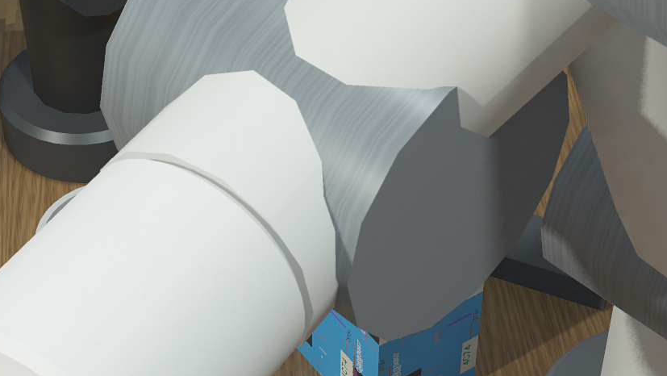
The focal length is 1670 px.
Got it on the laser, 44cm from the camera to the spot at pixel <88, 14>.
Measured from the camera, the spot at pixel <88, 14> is 44cm away.
